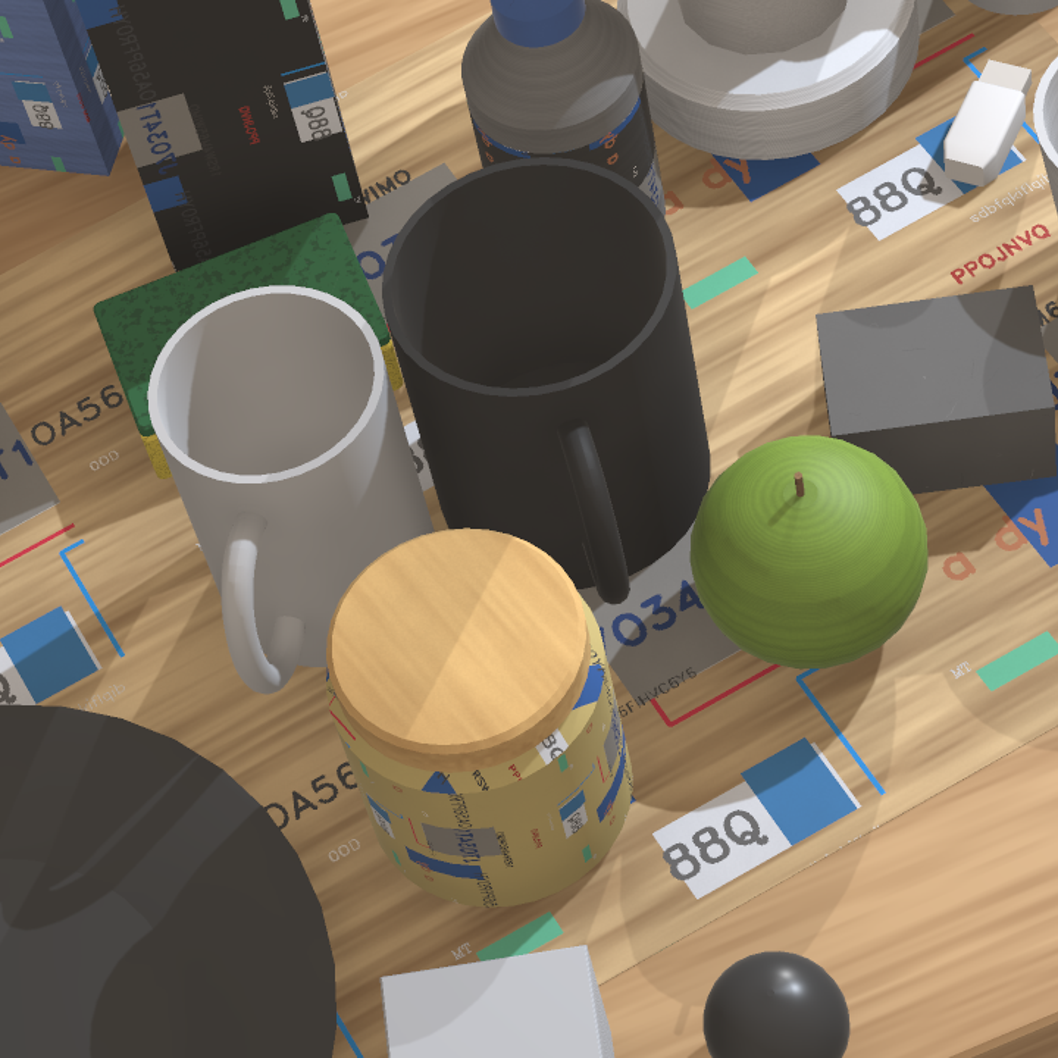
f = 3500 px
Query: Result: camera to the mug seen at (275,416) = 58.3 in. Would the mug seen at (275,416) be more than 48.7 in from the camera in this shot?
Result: Yes.
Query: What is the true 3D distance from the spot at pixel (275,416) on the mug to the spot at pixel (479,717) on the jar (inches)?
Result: I get 9 in.
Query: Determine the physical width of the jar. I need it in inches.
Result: 4.1 in wide.
